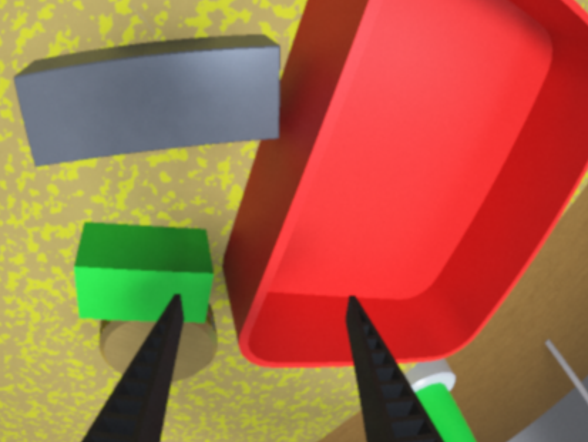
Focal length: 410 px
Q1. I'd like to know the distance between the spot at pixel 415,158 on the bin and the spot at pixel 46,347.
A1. 317 millimetres.

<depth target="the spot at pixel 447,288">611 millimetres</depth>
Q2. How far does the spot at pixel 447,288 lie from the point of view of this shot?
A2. 611 millimetres.

